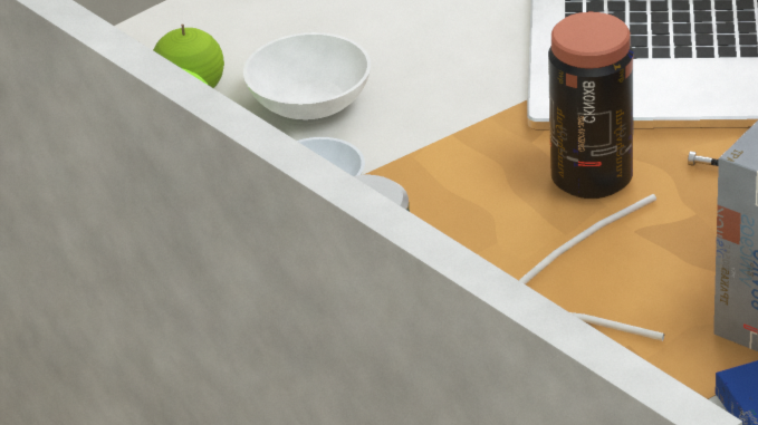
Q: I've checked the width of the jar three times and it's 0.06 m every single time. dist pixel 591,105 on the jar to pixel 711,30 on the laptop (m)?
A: 0.25 m
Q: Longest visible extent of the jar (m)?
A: 0.14 m
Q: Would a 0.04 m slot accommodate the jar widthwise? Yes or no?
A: no
